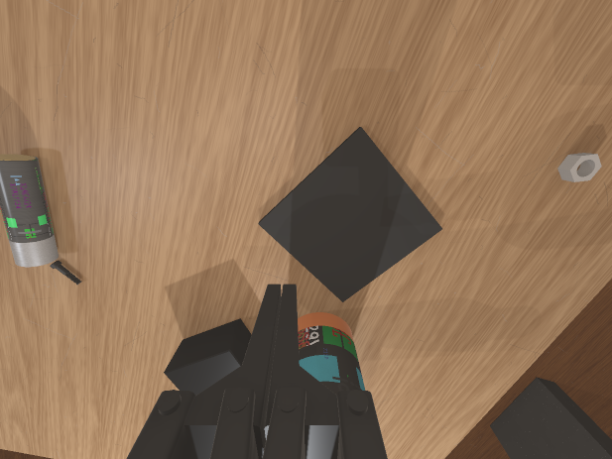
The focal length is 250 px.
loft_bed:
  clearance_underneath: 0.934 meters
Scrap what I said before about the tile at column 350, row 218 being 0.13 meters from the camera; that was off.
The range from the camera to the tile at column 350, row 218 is 0.169 meters.
